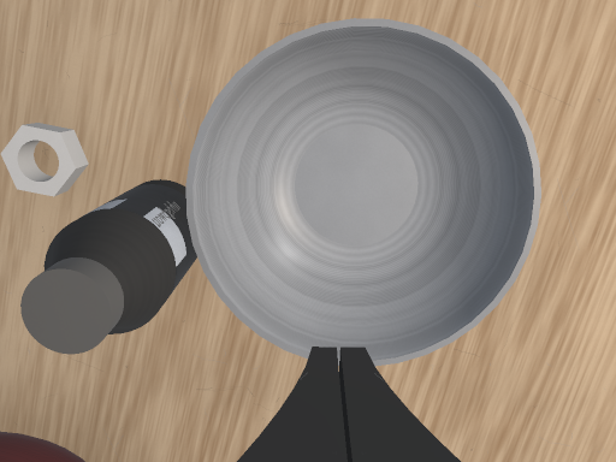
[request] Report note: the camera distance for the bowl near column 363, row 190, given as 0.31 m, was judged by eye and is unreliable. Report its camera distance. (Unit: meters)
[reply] 0.303 m
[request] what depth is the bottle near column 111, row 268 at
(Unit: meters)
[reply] 0.209 m
